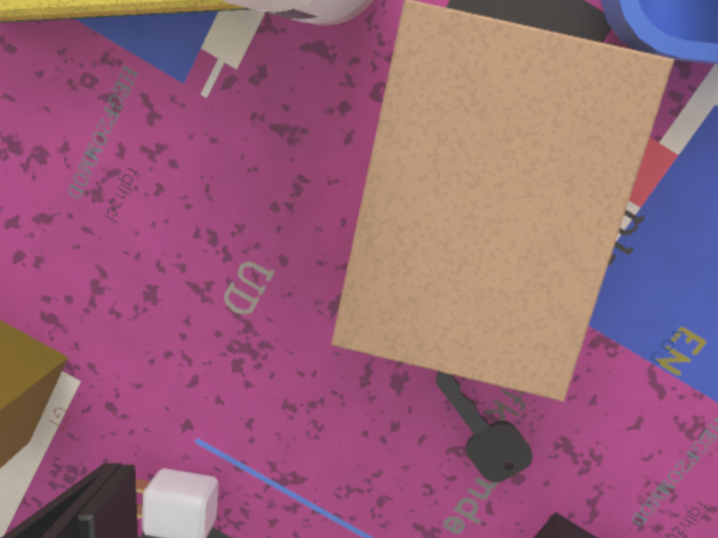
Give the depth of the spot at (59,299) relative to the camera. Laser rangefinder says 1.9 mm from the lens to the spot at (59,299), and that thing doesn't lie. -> I think there's been a mix-up: it looks like 286 mm, not 1.9 mm.
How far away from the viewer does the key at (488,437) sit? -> About 275 mm
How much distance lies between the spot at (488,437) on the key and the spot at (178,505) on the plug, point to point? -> About 131 mm
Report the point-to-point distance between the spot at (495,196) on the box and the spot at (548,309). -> About 42 mm
